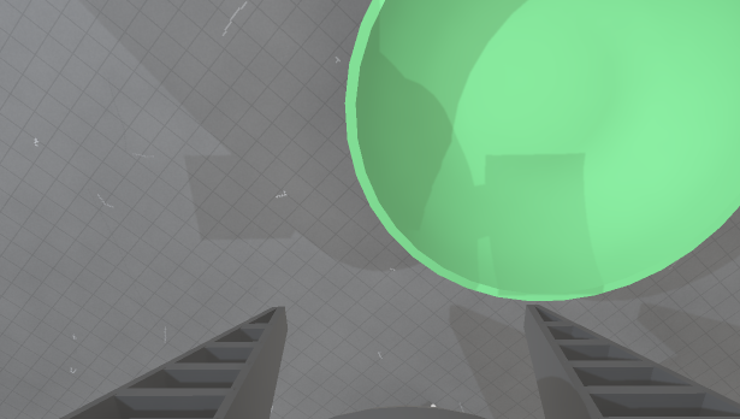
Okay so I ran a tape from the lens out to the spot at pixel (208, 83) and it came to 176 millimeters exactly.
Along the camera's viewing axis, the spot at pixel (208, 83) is 176 millimeters out.
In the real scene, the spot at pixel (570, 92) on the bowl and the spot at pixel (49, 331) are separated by 233 millimeters, point to point.
